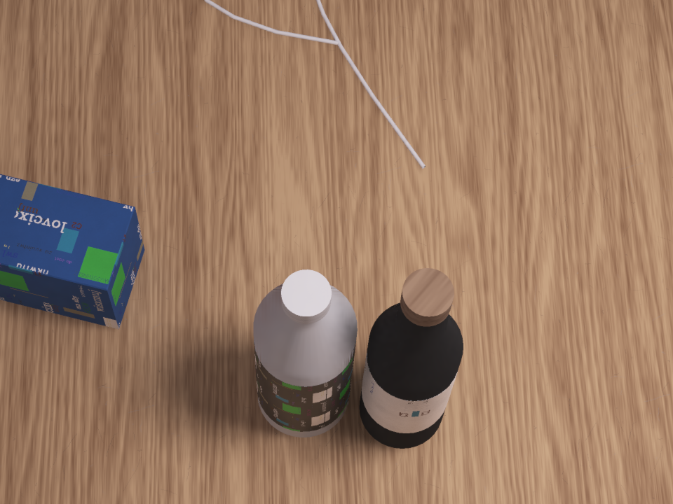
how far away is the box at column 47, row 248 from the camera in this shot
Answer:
It's 1058 millimeters away.
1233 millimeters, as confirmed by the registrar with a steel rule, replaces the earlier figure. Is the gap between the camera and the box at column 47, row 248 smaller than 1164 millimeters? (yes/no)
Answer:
no
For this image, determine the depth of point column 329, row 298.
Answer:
1073 millimeters.
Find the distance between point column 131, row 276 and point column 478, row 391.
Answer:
I get 307 millimeters.
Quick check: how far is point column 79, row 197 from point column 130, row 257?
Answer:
67 millimeters
